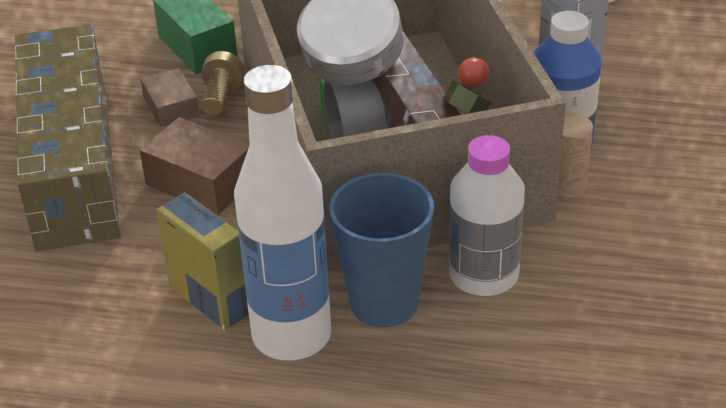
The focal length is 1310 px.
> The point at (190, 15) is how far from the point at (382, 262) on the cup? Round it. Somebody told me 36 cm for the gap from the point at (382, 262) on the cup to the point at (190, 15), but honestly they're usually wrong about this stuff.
42 cm
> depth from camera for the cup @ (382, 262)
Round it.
93 cm
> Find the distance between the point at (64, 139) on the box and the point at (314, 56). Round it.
21 cm
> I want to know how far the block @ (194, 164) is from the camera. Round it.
108 cm
